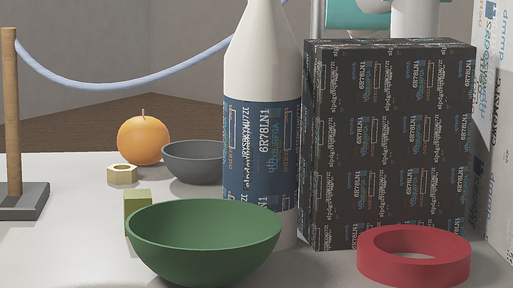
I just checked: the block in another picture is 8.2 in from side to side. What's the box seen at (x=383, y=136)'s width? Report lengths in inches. ~6.5 in.
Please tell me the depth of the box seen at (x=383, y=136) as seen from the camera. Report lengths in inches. ~35.6 in.
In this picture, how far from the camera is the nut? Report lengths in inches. ~43.9 in.
